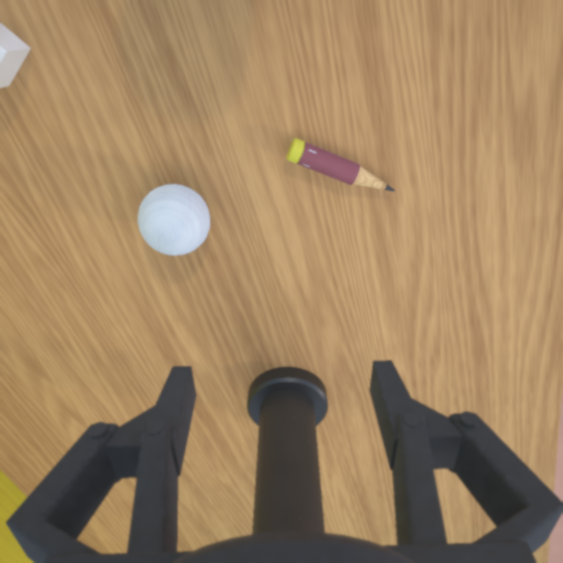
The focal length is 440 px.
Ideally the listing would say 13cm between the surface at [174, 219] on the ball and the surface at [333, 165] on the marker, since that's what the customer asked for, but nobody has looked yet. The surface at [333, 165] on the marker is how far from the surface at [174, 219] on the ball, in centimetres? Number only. 12.9
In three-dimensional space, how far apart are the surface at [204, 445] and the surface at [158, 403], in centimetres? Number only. 45.3
